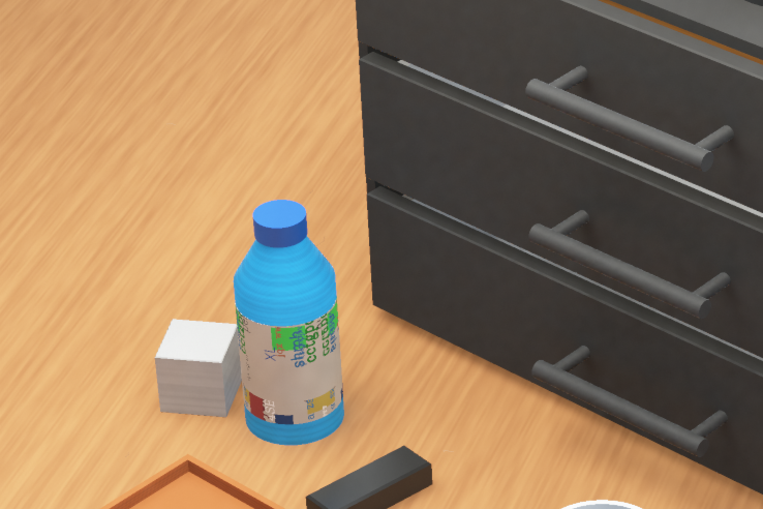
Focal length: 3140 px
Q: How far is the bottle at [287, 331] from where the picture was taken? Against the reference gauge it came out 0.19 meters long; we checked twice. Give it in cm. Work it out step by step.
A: Physical size ≈ 19.0 cm (as stated)
Edge pixels: (278, 199), (296, 444)
Size in pixels = √((296 - 278)² + (444 - 199)²) = 246 px
Distance = focal length · physical size / size in pixels = 3140 · 19.0 / 246 = 242.5 cm
